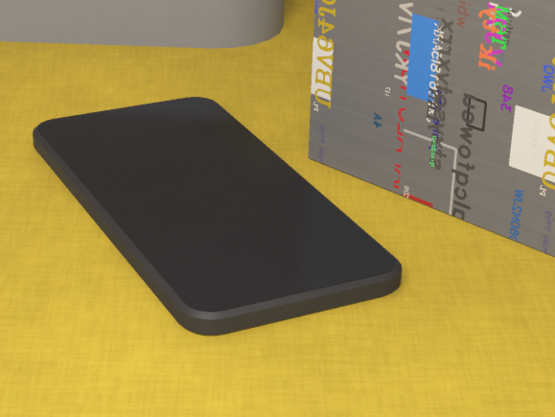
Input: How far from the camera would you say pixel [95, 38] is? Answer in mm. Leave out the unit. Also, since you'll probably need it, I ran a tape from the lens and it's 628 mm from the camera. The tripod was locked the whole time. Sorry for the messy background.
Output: 628
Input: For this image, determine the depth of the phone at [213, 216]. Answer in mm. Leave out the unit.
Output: 471
